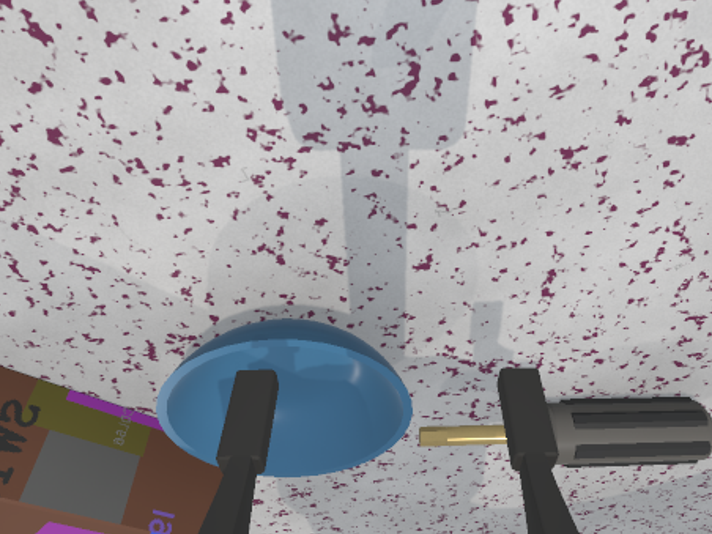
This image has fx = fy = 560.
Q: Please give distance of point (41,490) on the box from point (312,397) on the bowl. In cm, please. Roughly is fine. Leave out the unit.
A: 9
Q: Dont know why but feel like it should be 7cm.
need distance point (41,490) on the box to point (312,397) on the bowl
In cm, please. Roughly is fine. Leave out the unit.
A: 9
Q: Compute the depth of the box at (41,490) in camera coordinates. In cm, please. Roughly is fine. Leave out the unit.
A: 19
